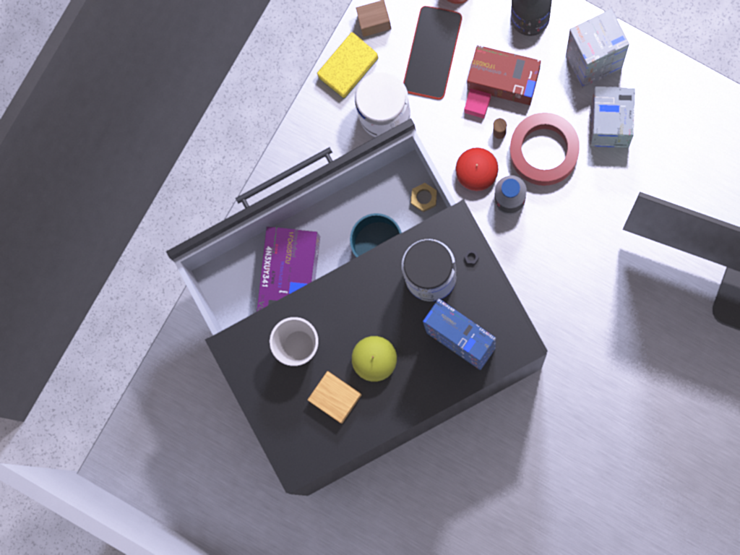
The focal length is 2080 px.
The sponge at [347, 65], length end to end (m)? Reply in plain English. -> I make the sponge at [347, 65] about 0.1 m.
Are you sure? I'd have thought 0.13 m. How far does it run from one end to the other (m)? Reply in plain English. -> 0.1 m.
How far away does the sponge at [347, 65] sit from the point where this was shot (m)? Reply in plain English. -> Somewhere near 3.47 m.
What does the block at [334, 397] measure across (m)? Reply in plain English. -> It's about 0.06 m across.
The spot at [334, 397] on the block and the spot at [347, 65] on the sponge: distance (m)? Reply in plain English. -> About 0.65 m.
